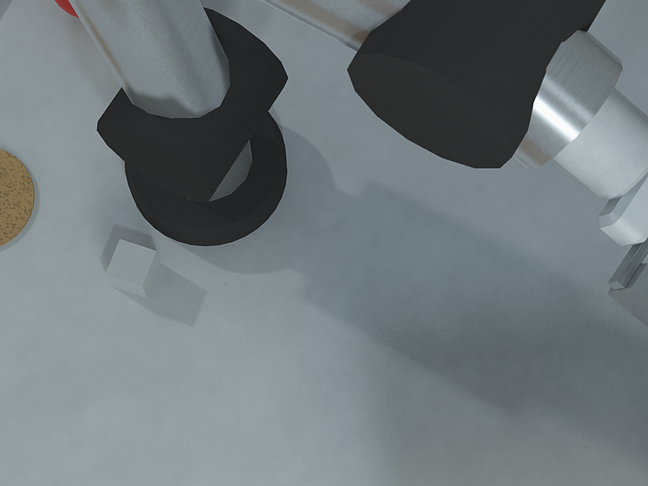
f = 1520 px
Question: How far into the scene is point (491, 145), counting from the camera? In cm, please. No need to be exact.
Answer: roughly 80 cm

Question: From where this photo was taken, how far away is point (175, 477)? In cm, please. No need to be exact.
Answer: roughly 119 cm

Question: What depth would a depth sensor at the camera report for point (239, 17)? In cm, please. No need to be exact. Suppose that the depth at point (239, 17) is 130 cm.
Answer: 130 cm

